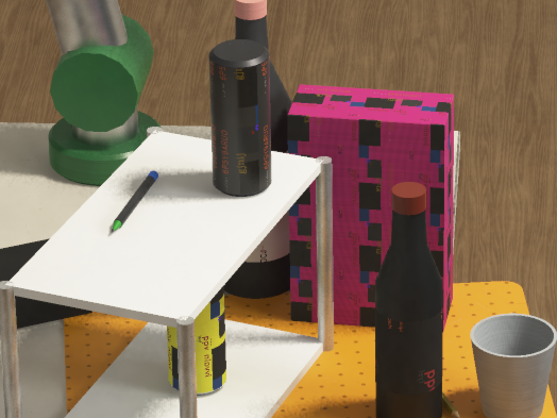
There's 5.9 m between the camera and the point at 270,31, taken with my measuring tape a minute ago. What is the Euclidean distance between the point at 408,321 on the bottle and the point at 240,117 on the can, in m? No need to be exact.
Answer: 0.2 m
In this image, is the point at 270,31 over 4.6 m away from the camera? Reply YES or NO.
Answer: YES
